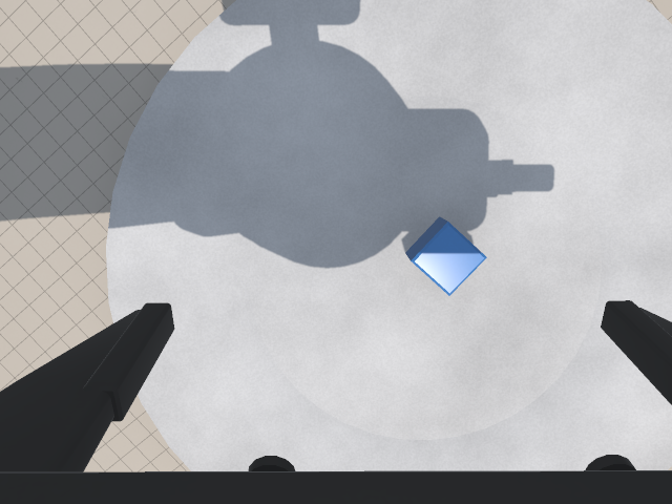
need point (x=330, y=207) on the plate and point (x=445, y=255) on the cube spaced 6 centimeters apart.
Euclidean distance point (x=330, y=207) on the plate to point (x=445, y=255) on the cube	5 centimeters
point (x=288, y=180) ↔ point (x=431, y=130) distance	5 centimeters
